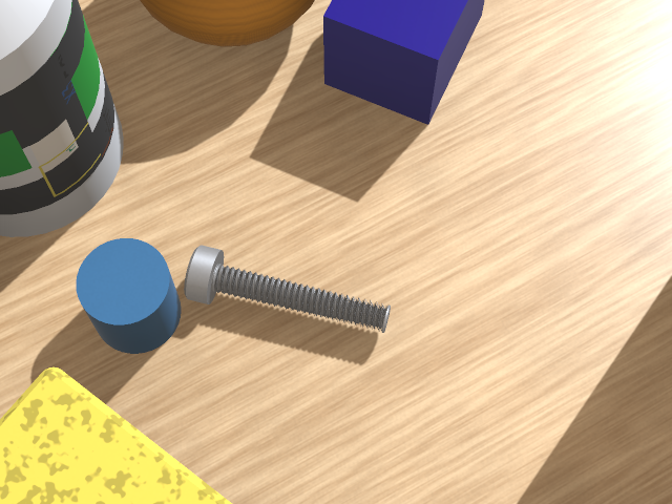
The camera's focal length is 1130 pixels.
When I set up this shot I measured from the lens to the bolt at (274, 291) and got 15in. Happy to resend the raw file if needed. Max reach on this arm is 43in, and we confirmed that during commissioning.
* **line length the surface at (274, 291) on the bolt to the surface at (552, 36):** 6in
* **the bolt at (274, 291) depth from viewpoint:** 15in
